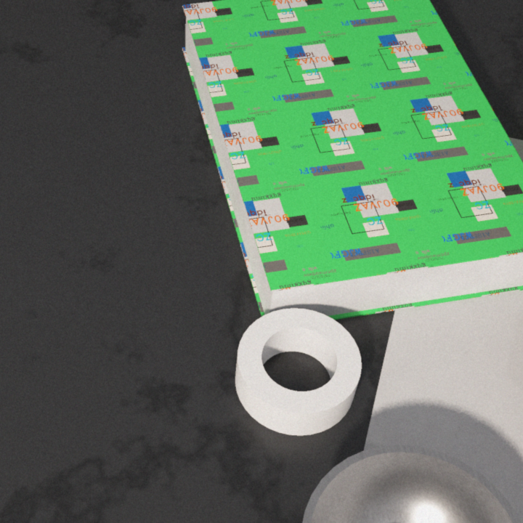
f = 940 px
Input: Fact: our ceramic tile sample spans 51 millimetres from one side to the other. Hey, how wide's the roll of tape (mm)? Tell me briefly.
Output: Just about 51 millimetres.
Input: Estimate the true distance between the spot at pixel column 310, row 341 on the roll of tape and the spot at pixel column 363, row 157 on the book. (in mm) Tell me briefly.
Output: Just about 99 millimetres.
